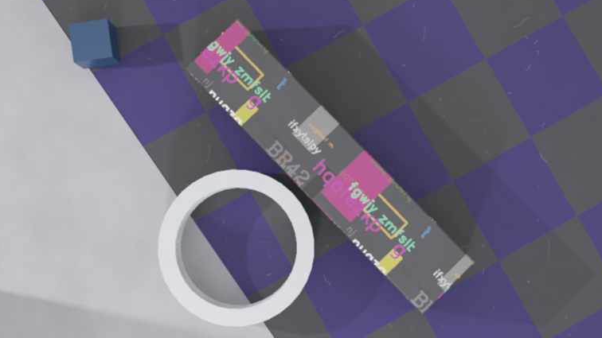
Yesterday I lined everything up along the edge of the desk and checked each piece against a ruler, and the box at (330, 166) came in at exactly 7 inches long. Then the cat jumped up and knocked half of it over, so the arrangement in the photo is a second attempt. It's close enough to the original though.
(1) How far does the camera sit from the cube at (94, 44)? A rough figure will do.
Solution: 18 inches
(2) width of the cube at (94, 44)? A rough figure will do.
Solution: 1 inch
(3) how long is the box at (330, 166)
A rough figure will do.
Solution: 7 inches
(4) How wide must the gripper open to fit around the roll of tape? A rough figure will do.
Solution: 3 inches
